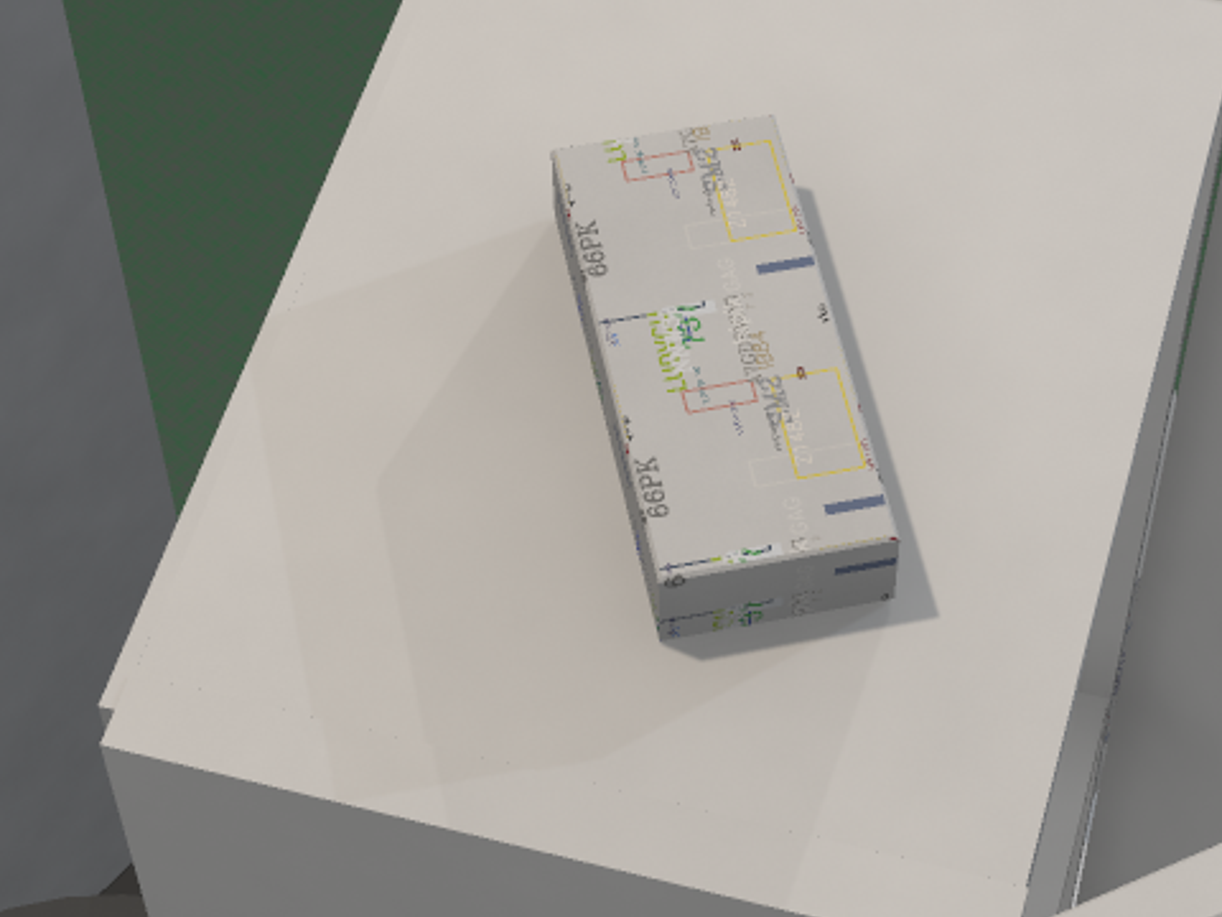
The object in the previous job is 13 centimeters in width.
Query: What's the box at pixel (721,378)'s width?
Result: 4.8 centimeters.
